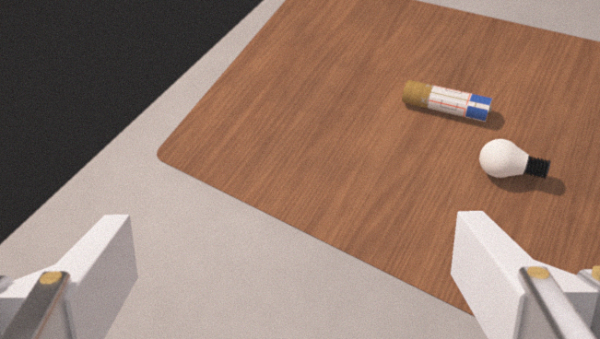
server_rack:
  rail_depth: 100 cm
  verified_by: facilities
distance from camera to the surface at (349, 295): 31 cm
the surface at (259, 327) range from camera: 30.7 cm
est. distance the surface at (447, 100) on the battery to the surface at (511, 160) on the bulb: 7 cm
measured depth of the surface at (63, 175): 65.5 cm
